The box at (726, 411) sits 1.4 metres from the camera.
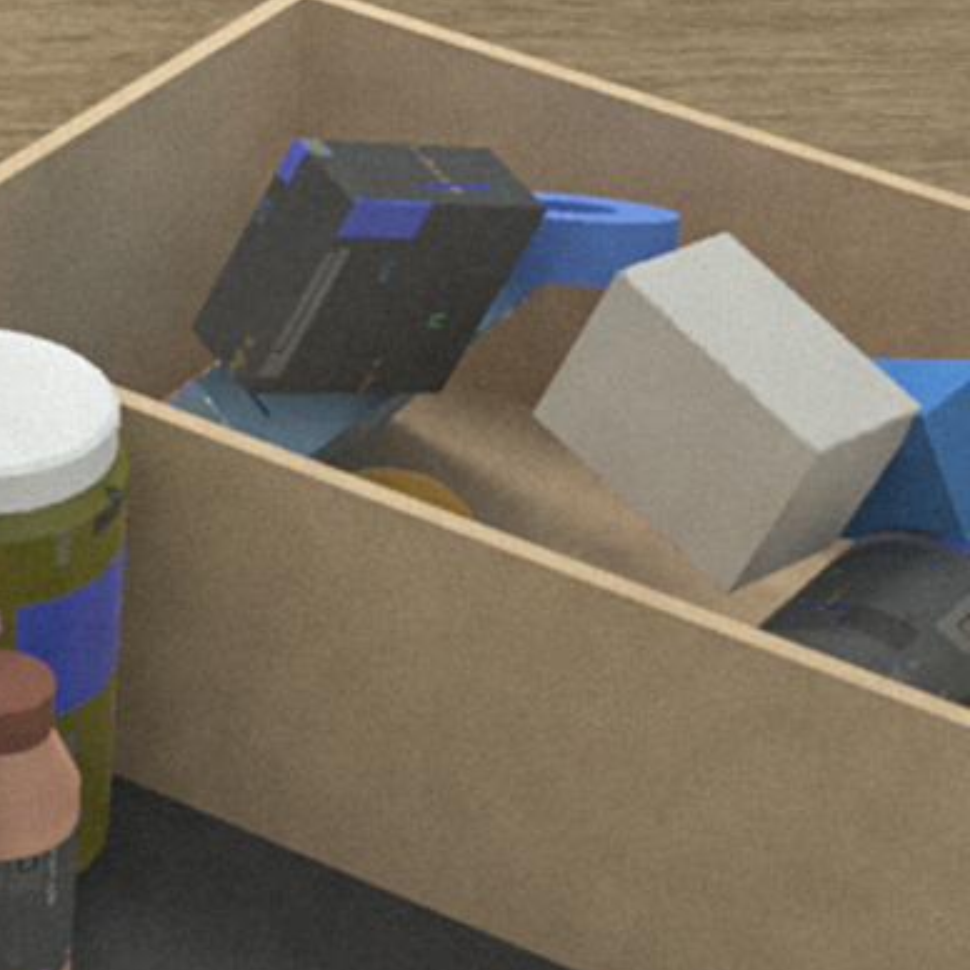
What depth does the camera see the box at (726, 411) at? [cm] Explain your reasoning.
Distance = 140.0 cm (your figure)
There's nothing to calculate: the depth is 140.0 cm.
